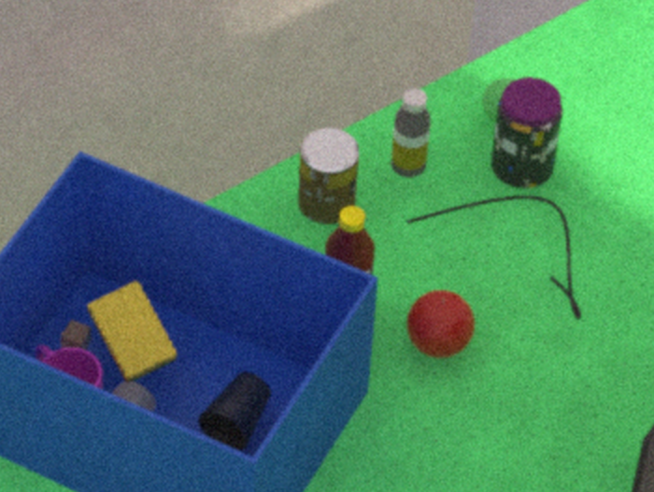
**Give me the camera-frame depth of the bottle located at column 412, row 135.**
Around 3.47m.

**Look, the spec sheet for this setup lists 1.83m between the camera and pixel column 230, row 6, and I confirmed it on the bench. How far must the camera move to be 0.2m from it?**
1.63m.

